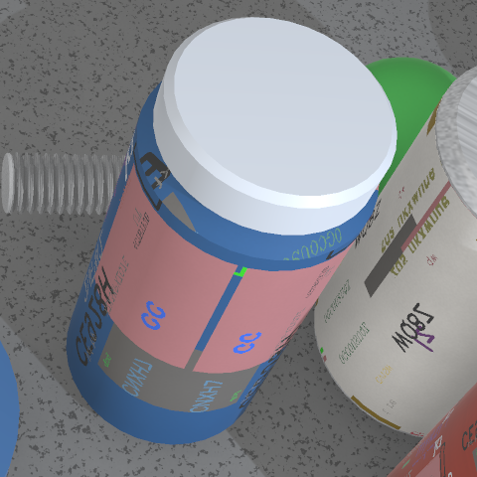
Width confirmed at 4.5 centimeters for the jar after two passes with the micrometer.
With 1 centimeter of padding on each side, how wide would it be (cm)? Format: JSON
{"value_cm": 6.5}
